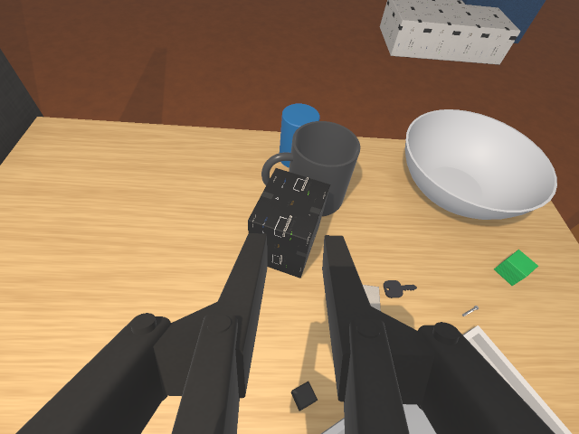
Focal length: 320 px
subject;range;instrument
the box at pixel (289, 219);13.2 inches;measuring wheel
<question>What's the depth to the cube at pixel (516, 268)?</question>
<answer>15.5 inches</answer>
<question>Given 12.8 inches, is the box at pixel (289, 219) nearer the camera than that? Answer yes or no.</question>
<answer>no</answer>
